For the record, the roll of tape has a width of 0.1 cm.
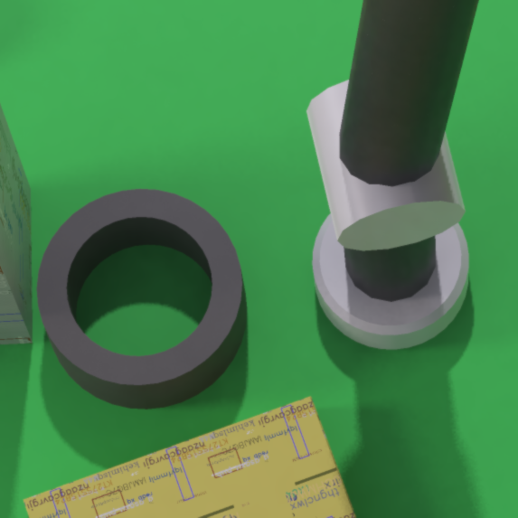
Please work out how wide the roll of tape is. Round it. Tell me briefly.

That 0.1 cm doesn't fit this picture. I'd estimate 0.1m.

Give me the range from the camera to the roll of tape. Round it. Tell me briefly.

Maybe 1.8m.

